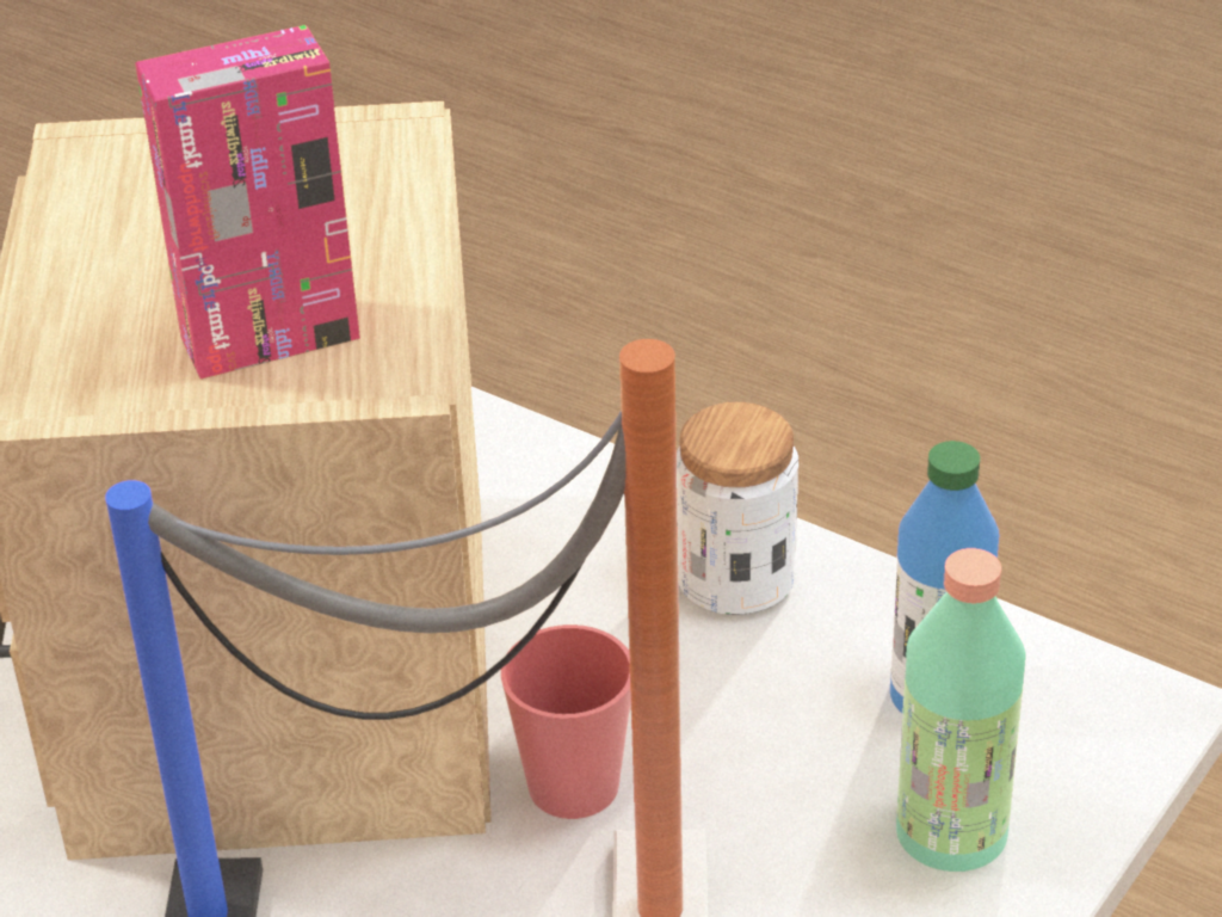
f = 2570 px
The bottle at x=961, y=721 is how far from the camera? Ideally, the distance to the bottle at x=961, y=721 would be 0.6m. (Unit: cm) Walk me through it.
Real span: about 6.5 cm
Endpoints: (903, 705), (1020, 715)
Span in the image = sqrt((1020 - 903)^2 + (715 - 705)^2) = 117 px
Depth = focal length * real span / span in the image = 2570 * 6.5 / 117 = 142.8 cm
